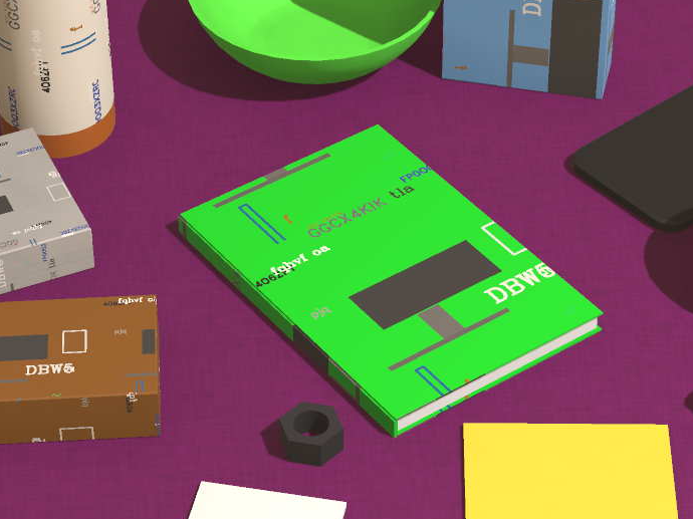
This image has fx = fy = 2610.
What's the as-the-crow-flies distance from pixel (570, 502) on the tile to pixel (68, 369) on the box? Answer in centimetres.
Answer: 23.3 centimeters
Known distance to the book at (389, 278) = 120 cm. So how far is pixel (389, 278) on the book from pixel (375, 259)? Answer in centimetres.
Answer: 1.5 centimeters
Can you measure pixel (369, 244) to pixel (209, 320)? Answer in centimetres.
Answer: 8.5 centimeters
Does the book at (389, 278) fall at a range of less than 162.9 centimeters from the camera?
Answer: Yes
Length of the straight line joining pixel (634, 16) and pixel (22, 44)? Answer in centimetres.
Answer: 33.4 centimeters
